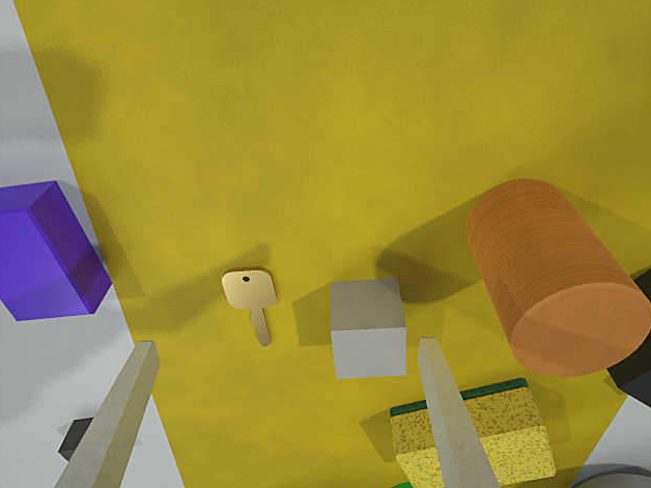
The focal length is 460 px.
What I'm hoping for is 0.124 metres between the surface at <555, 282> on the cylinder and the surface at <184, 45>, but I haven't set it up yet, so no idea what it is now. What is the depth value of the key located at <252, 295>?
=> The key located at <252, 295> sits 0.259 metres from the camera.
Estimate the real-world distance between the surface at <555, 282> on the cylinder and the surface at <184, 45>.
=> A string stretched from the surface at <555, 282> on the cylinder to the surface at <184, 45> would measure 0.168 metres.
